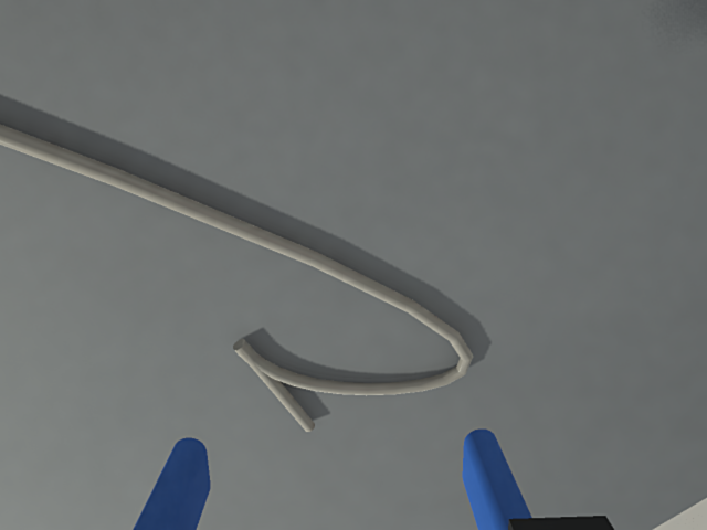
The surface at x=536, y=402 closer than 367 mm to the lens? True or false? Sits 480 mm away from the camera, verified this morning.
False
